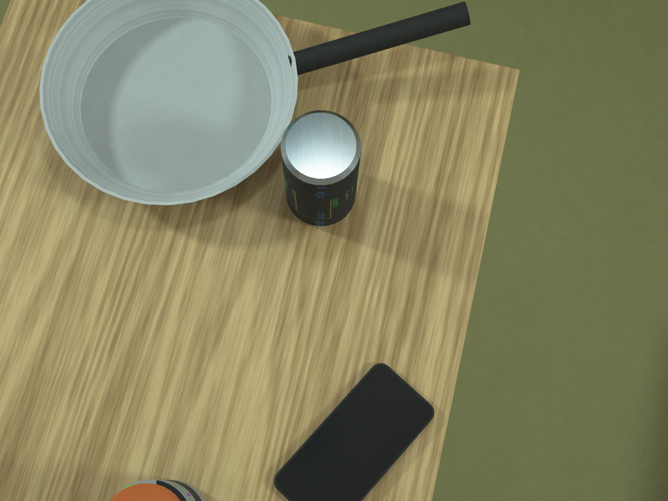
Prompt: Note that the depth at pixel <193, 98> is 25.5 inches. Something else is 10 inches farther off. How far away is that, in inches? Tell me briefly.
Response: It works out to 35.5 inches.

